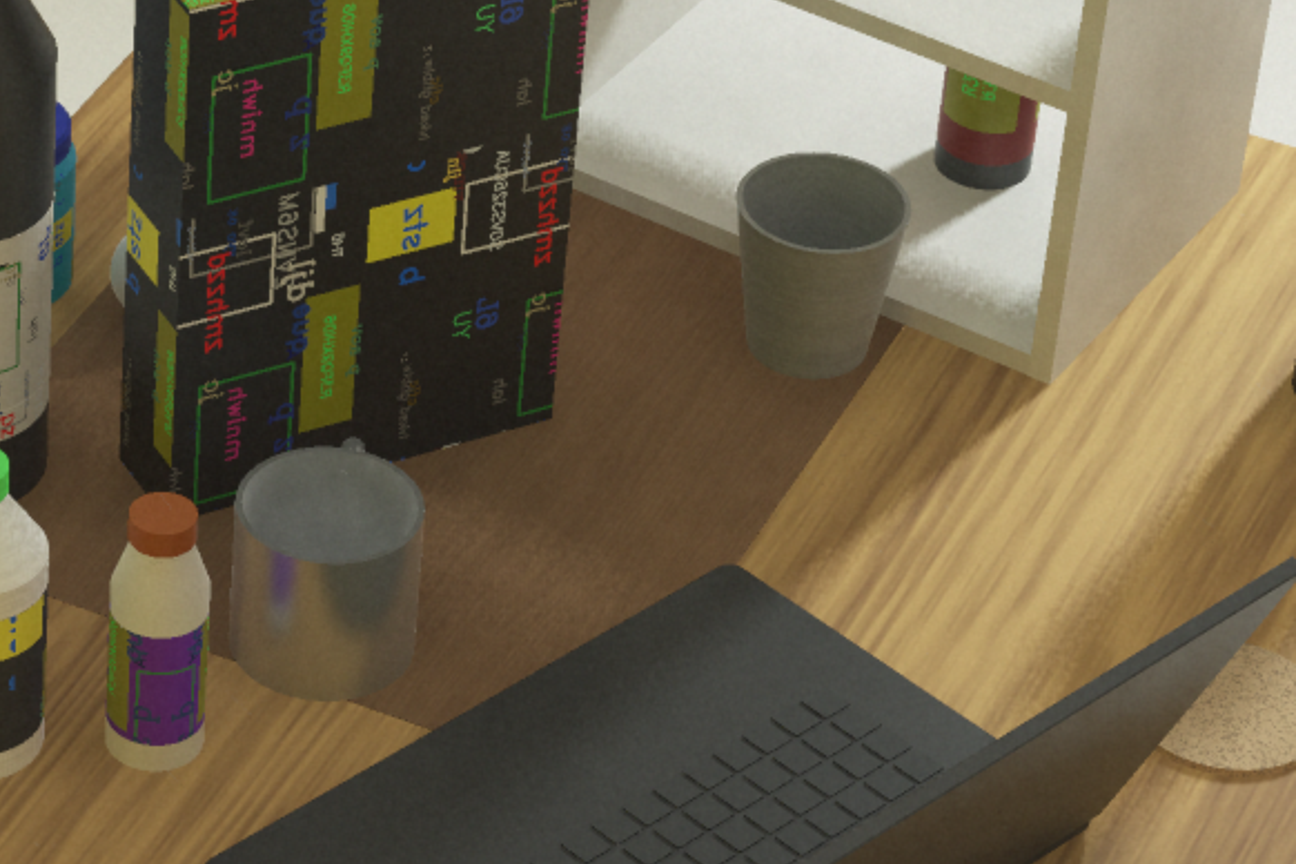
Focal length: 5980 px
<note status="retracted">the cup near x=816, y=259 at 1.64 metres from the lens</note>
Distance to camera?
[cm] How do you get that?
Actual size ≈ 7.2 cm
Opposite edges: (742, 264), (894, 264)
Apparent size = 894 - 742 = 152 px
Distance = focal length × actual size / apparent size = 5980 × 7.2 / 152 = 283.3 cm
